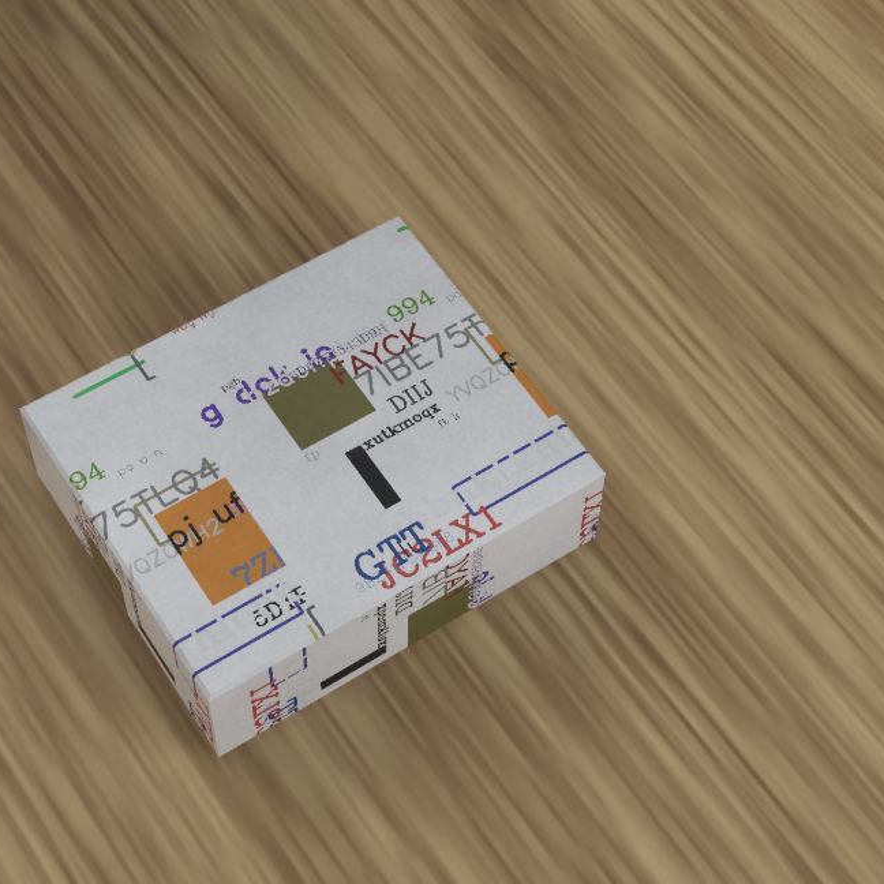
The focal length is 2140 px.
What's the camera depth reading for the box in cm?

39.9 cm.

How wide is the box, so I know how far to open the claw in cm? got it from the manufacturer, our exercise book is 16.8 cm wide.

8.8 cm.

